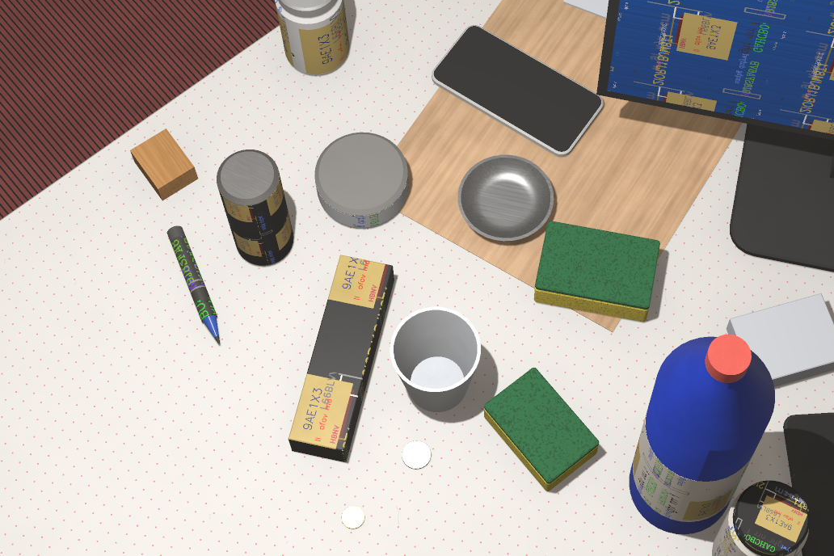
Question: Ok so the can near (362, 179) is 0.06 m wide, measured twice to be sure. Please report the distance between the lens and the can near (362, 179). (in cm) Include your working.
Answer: Actual size ≈ 6.0 cm (your figure)
Opposite edges: (315, 180), (408, 180)
Size in the image = 408 − 315 = 93 px
Focal length ≈ 1680 px
Distance = focal length × actual size / size in the image = 1680 × 6.0 / 93 = 108.4 cm
